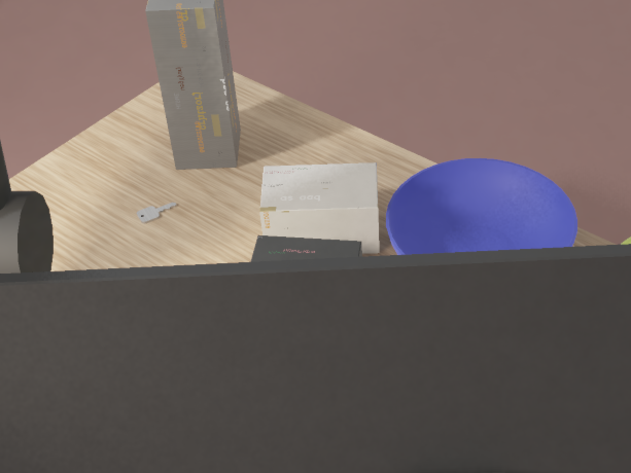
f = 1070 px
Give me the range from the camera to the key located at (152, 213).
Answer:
120.4 cm, roughly.
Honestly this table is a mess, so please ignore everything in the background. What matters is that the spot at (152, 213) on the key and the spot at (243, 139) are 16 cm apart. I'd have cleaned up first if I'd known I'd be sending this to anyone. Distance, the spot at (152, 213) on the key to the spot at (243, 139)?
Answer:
From what you told me, 16 cm.
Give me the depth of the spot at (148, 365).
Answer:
52.9 cm.
